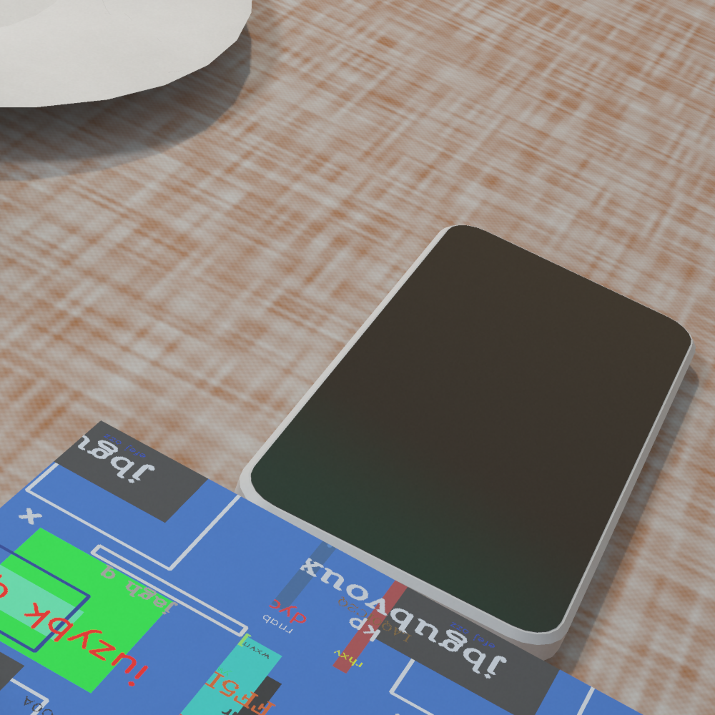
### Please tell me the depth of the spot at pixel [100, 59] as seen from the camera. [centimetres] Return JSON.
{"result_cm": 52.1}

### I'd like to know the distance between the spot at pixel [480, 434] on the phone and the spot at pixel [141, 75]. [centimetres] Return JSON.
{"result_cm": 15.3}

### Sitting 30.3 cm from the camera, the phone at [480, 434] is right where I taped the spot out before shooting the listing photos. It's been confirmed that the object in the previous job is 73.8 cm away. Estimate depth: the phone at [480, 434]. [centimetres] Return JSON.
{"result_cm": 30.3}

